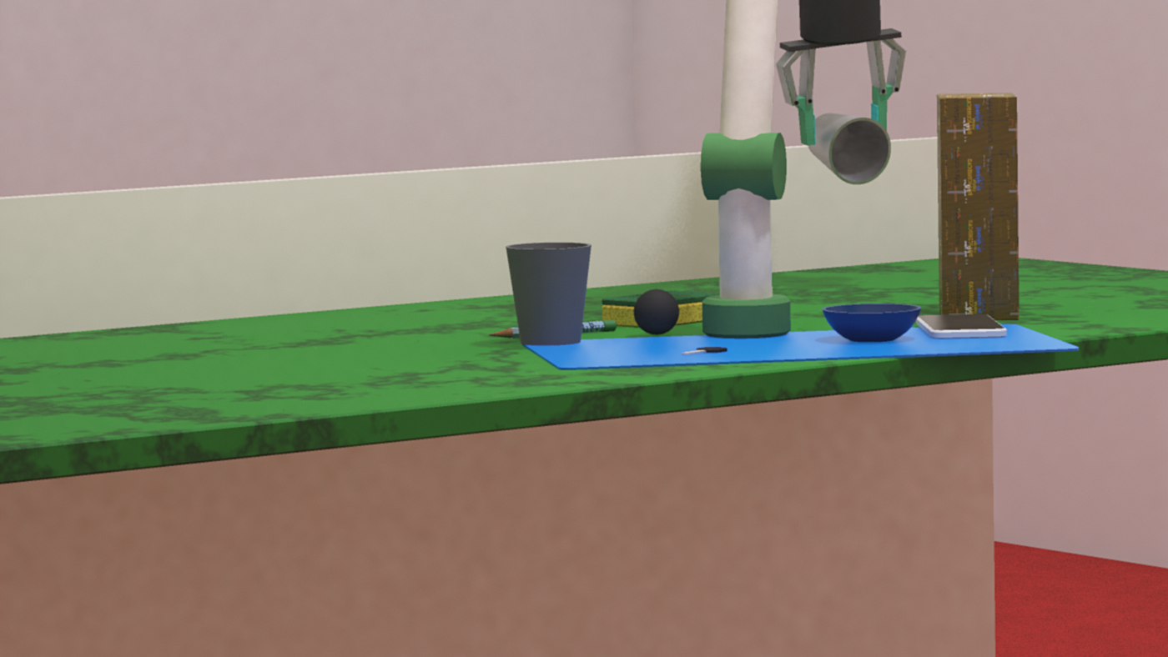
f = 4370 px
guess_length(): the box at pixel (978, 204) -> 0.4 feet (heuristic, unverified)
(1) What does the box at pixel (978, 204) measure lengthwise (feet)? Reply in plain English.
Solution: It comes to about 0.7 feet.
